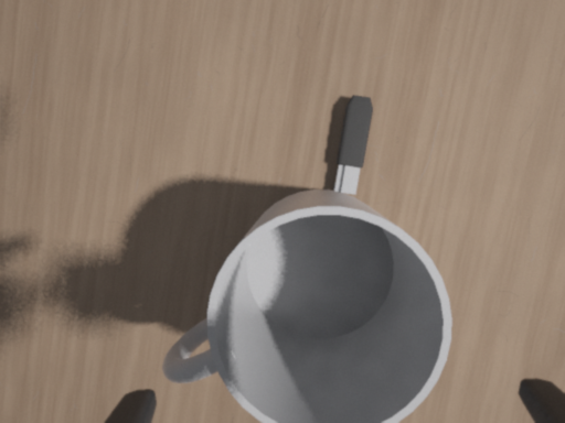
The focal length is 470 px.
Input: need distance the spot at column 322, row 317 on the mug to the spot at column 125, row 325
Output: 0.119 m
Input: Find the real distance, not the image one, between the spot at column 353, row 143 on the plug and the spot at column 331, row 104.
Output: 0.028 m
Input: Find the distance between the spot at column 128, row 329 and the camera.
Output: 0.287 m
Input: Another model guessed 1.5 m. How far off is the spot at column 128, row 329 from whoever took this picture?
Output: 0.287 m
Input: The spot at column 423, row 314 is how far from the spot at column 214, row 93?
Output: 0.163 m
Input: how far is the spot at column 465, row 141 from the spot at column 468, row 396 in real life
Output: 0.15 m
